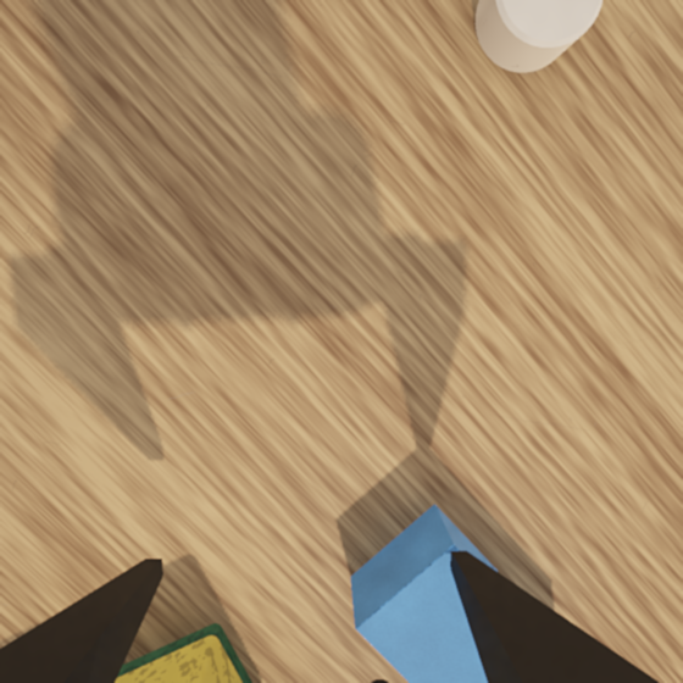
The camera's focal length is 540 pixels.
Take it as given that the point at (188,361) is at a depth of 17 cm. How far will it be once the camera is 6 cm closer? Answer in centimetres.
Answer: 11 cm
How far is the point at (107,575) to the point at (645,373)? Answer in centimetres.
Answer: 18.9 cm
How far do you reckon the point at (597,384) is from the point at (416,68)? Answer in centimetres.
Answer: 11.4 cm
